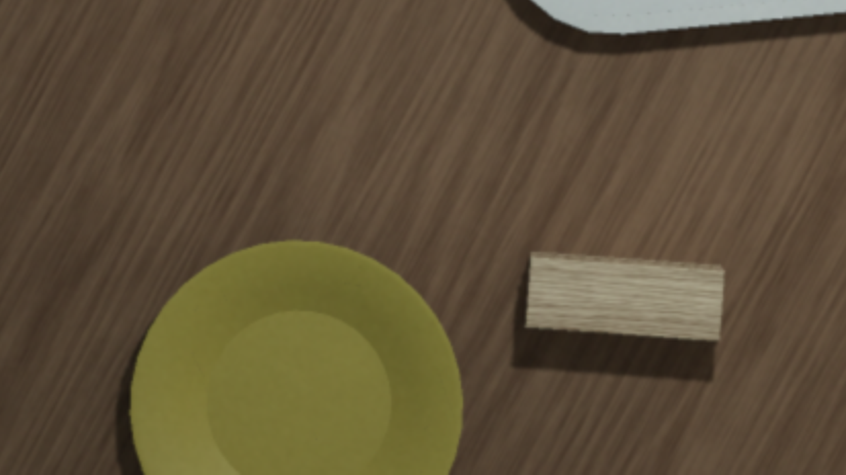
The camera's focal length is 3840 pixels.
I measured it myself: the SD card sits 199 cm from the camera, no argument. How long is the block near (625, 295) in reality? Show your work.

Depth: about 177.2 cm
Edges: (530, 289), (722, 303)
Size in pixels = sqrt((722 - 530)^2 + (303 - 289)^2) = 193 px
Actual size = depth * size in pixels / focal length = 177.2 * 193 / 3840 = 8.9 cm
